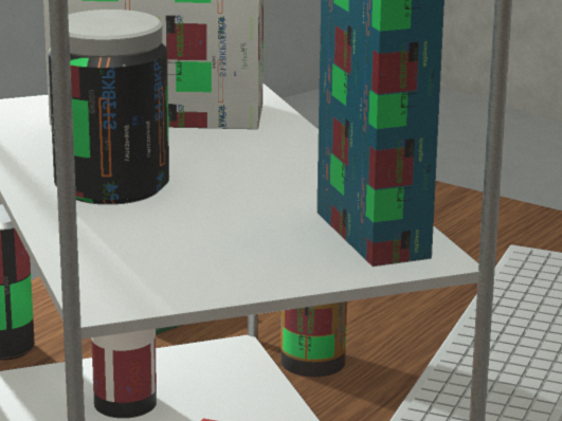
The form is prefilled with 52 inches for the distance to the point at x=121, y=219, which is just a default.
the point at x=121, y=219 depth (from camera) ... 40 inches
